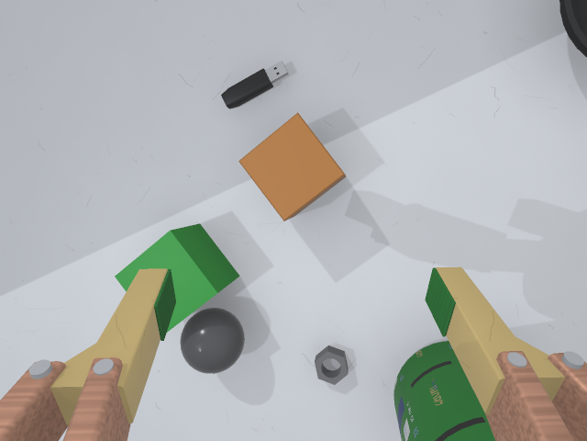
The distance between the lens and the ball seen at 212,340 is 23 centimetres.
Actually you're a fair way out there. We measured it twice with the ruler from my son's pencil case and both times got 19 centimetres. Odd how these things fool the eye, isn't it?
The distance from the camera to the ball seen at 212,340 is 19 centimetres.
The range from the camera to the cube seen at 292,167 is 17 centimetres.
